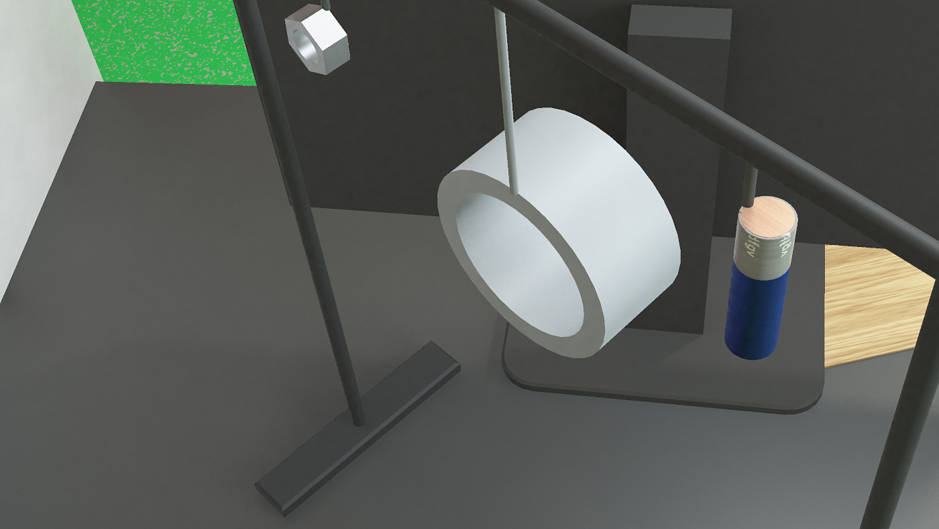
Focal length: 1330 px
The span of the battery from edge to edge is 1.8 cm.
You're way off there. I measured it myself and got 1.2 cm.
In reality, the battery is 1.2 cm wide.
